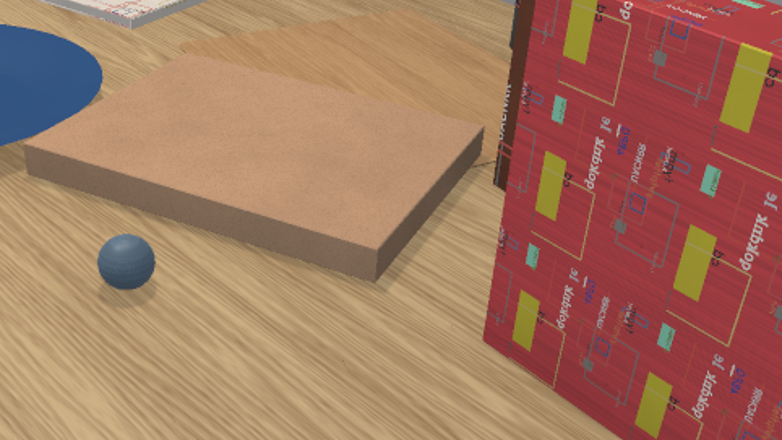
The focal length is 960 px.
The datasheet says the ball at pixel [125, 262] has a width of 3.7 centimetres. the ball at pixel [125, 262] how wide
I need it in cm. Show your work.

Actual size ≈ 3.7 cm (as stated)
No estimate is needed, so the answer is 3.7 cm.
